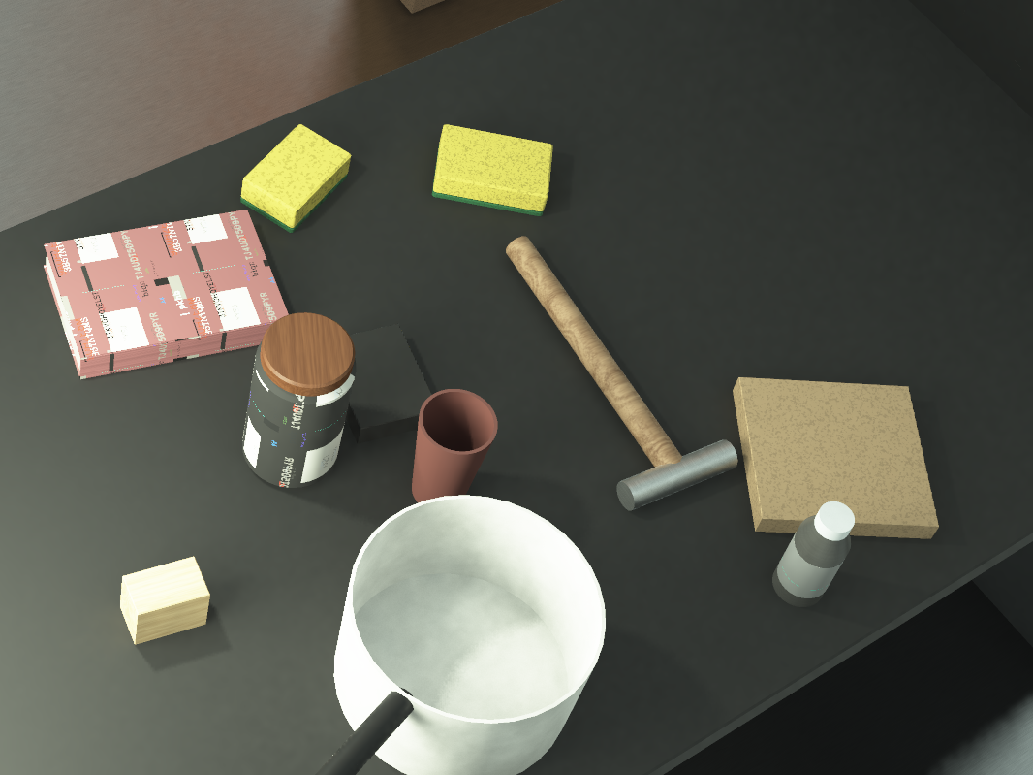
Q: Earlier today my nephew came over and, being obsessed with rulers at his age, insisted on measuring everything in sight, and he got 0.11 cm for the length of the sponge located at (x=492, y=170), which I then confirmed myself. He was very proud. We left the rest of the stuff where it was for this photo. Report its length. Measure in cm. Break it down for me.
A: 0.11 cm can't be right, so I'll go by the picture.
Depth ≈ 203.0 cm
Edges: (437, 160), (549, 181)
Size in the image = √((549 - 437)² + (181 - 160)²) = 114 px
Focal length ≈ 2160 px
True size = depth · size in the image / focal length = 203.0 · 114 / 2160 = 10.7 cm
